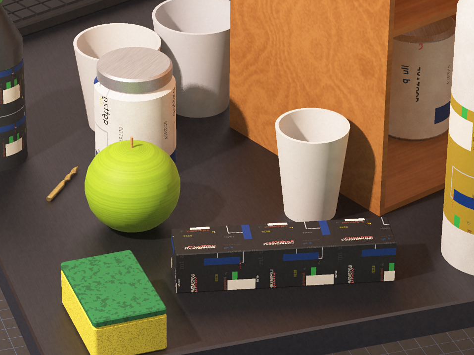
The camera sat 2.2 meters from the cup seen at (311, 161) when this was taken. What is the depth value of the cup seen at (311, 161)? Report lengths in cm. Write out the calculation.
Depth ≈ 220.0 cm (from the question)
So the depth is 220.0 cm.
